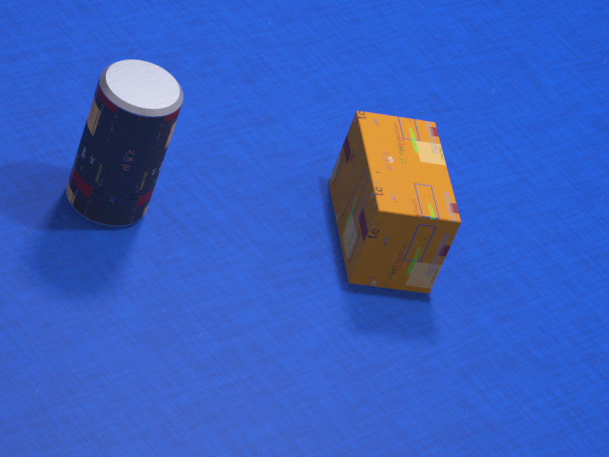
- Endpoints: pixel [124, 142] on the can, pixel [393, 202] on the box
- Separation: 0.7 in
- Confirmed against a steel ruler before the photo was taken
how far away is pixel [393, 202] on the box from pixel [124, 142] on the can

Roughly 0.7 ft. The 0.7 in figure must have the wrong number or unit.

